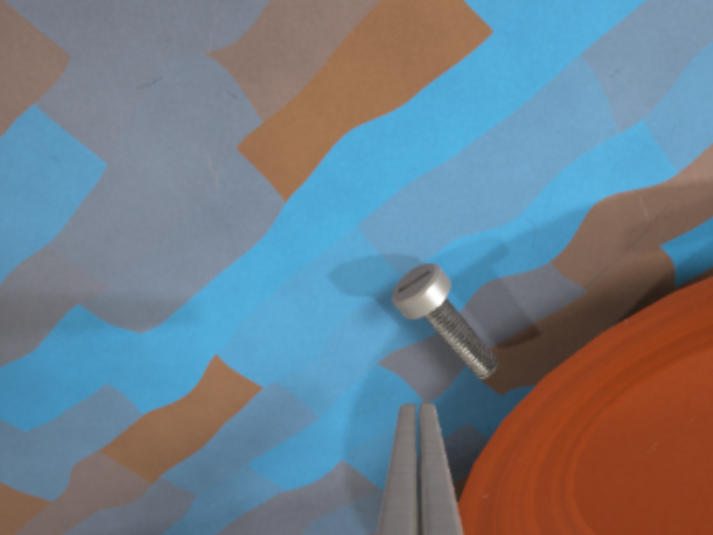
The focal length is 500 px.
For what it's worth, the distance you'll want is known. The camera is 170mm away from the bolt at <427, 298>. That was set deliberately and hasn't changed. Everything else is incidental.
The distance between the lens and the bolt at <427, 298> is 170mm.
